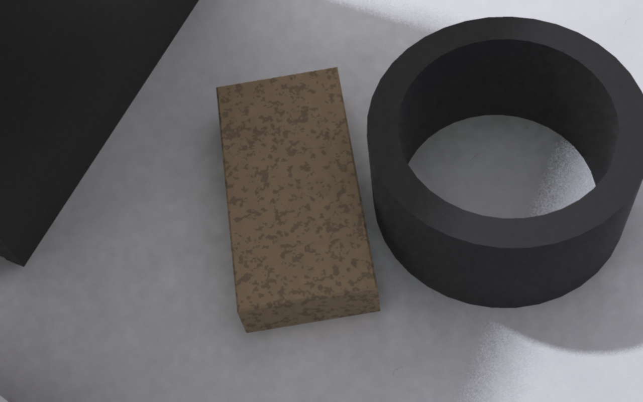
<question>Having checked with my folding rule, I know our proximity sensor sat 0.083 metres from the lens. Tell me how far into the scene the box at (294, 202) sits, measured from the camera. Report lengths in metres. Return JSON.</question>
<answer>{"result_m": 0.346}</answer>
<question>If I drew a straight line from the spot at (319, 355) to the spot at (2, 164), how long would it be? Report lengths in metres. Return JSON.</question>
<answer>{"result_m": 0.135}</answer>
